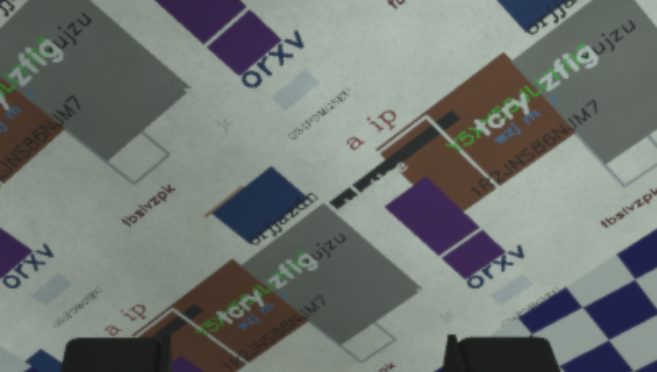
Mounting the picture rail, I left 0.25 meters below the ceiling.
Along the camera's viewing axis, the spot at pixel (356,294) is 0.457 meters out.
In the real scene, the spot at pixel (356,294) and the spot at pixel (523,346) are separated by 0.325 meters, point to point.
